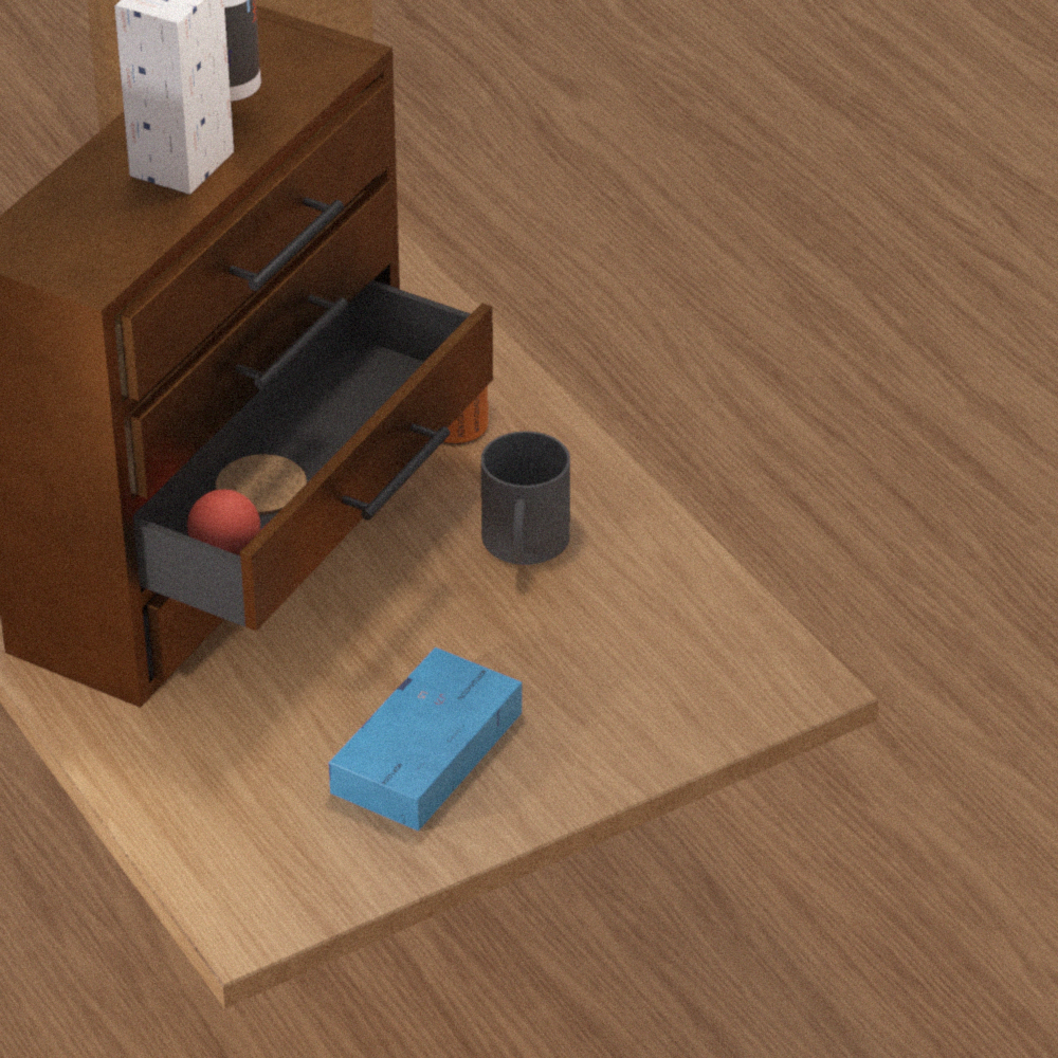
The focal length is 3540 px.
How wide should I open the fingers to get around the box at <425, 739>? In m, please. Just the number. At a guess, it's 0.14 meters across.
0.1

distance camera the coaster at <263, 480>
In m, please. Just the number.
3.34

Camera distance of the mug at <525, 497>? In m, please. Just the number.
3.4

